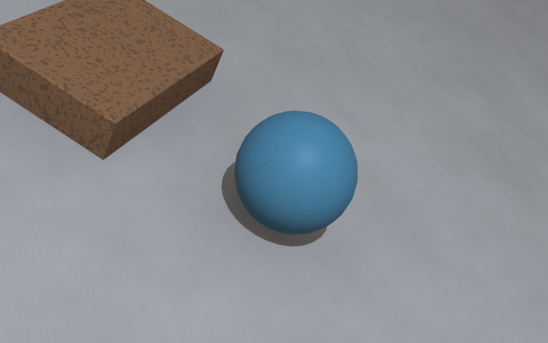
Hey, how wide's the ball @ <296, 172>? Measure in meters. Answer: About 0.05 m
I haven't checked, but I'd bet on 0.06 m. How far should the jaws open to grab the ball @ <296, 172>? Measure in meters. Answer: About 0.05 m
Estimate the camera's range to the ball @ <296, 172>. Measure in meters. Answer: About 0.29 m
